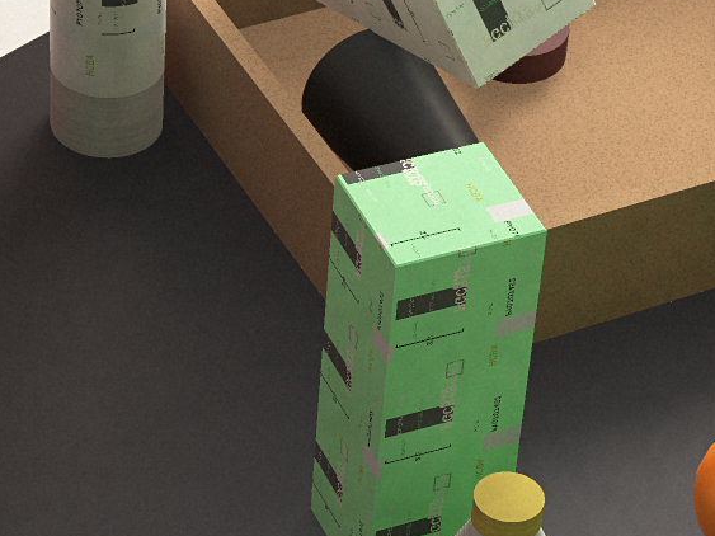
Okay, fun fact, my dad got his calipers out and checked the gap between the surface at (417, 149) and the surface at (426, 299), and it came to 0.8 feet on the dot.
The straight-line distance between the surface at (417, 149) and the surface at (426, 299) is 0.8 feet.
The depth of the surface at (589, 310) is 4.8 feet.
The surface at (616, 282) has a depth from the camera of 4.8 feet.
